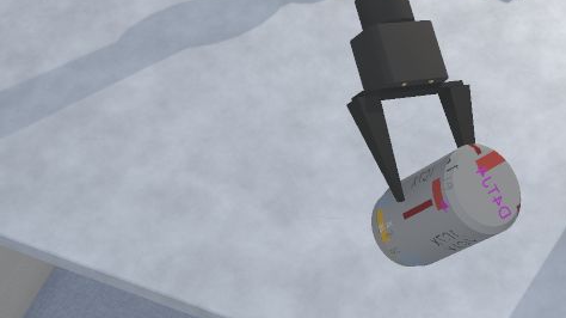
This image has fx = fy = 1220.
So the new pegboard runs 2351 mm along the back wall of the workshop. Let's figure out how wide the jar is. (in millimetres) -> 84 mm
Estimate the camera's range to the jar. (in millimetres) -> 1121 mm
